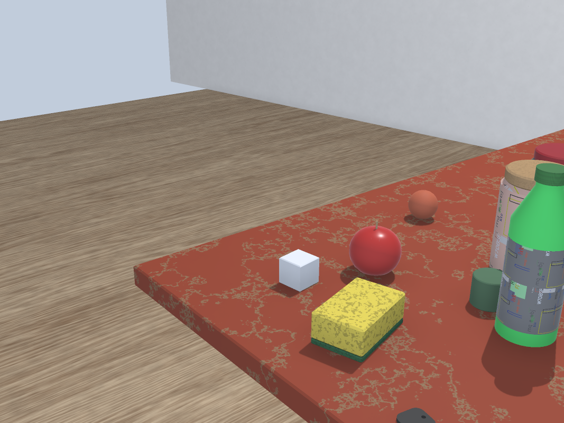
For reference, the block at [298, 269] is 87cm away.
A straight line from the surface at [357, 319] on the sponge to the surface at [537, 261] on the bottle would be 21cm long.
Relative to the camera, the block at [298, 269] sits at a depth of 87cm.
